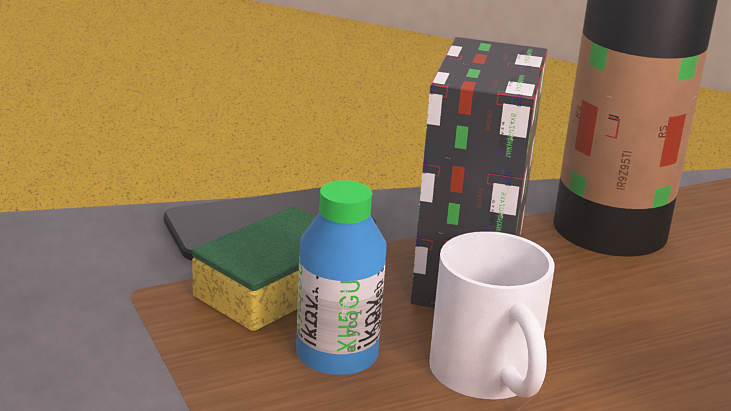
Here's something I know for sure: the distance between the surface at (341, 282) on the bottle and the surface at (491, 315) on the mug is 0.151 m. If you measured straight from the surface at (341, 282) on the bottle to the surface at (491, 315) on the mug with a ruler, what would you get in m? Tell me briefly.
From what you told me, 0.151 m.

